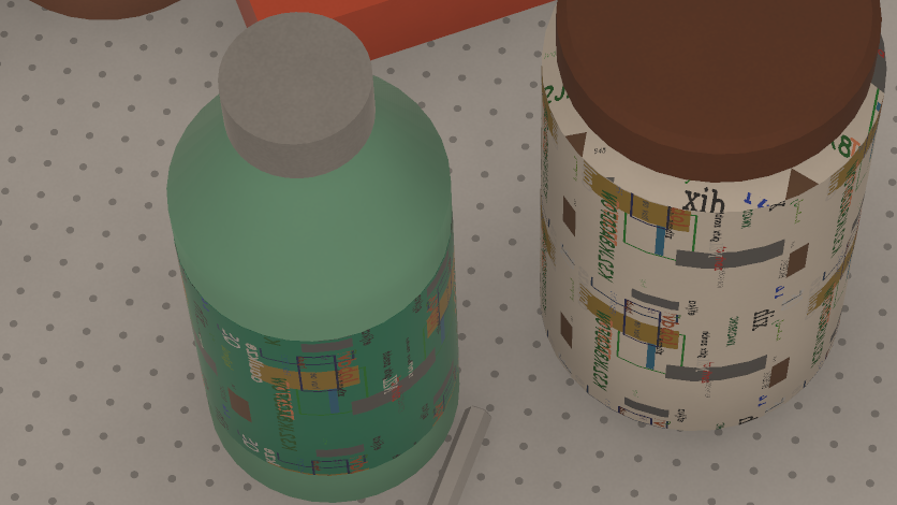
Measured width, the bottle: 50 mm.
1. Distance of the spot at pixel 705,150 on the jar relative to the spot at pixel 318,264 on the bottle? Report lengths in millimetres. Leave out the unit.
71
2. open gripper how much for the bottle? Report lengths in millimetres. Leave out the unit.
50
